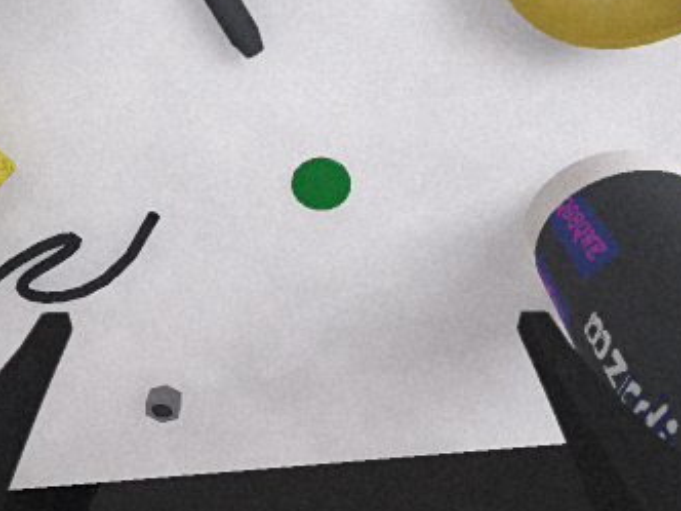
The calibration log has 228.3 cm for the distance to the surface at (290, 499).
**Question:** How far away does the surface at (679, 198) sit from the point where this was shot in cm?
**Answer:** The depth is 20.2 cm.

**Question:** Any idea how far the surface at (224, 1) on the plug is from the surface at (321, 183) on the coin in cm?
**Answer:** Straight line: 8.5 cm.

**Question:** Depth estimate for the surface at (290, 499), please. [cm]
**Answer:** 228.3 cm from the camera.

